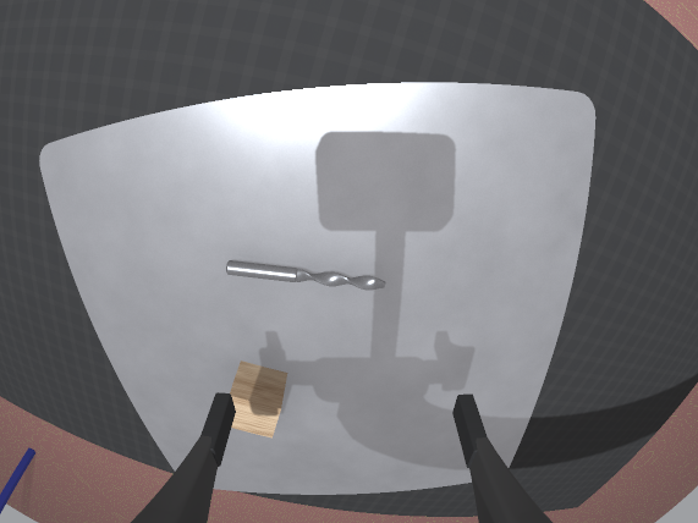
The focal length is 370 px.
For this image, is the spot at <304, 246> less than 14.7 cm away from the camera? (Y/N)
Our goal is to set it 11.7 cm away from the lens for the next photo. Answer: N.
